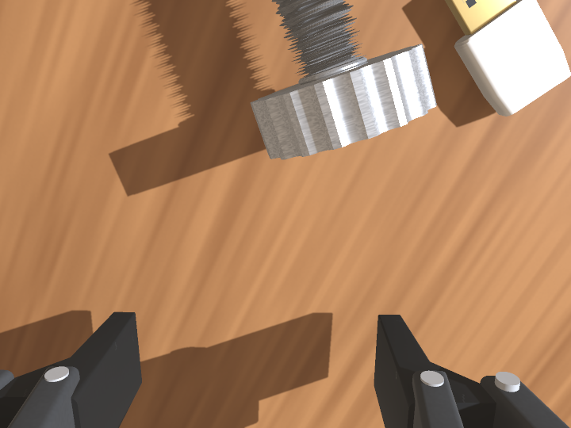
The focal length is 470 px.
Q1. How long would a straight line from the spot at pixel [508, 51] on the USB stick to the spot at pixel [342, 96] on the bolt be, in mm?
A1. Going straight from the spot at pixel [508, 51] on the USB stick to the spot at pixel [342, 96] on the bolt covers 51 millimetres.

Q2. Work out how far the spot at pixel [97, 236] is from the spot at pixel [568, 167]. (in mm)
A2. The vector from the spot at pixel [97, 236] to the spot at pixel [568, 167] has a length of 132 millimetres.

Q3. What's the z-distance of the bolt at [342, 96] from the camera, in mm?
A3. Seen from the camera, the bolt at [342, 96] lies at a depth of 85 millimetres.

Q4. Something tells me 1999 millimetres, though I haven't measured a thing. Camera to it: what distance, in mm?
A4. The bolt at [342, 96] sits 85 millimetres from the camera.

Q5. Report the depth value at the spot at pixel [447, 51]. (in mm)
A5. The distance from the camera to the spot at pixel [447, 51] is 117 millimetres.

